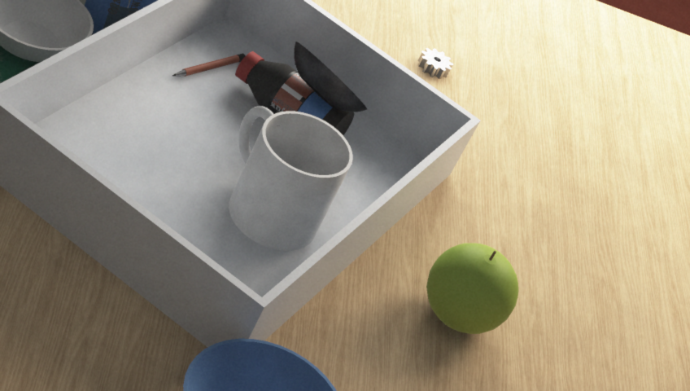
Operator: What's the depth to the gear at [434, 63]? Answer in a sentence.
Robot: It's about 1.69 m away.
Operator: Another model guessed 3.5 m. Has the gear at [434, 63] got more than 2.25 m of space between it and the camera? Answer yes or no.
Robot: No
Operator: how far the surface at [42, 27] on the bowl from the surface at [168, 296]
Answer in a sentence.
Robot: The distance is about 0.36 m.
